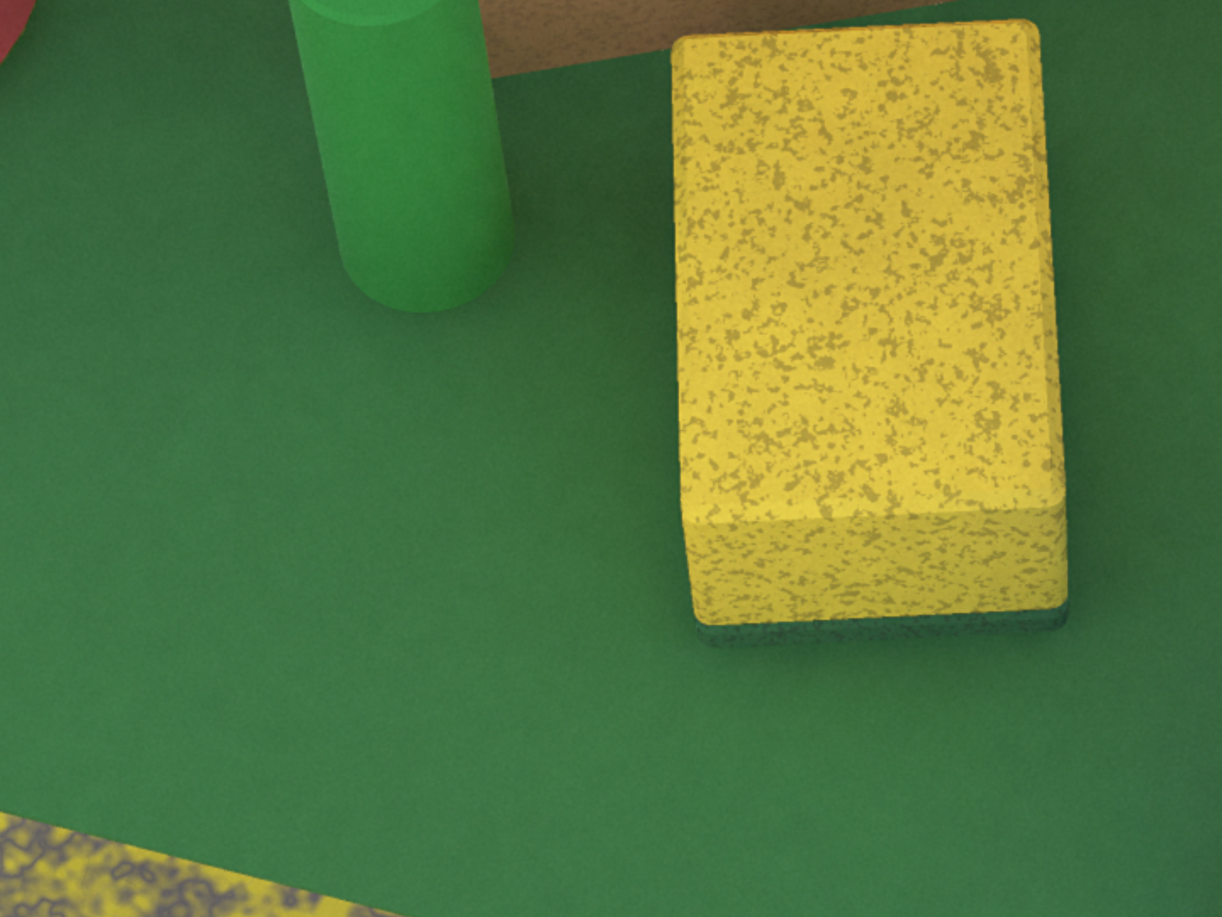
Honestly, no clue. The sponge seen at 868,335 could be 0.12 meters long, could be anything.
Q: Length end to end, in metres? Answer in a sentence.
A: The overall length of the sponge seen at 868,335 works out to 0.094 meters.
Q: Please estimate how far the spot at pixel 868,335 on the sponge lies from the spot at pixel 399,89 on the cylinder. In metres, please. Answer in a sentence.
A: In the real scene, the spot at pixel 868,335 on the sponge and the spot at pixel 399,89 on the cylinder are separated by 0.078 meters, point to point.
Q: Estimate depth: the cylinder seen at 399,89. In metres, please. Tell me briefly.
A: The cylinder seen at 399,89 sits 0.923 meters from the camera.
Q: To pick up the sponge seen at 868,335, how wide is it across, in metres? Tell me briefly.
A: The width of the sponge seen at 868,335 is 0.056 meters.
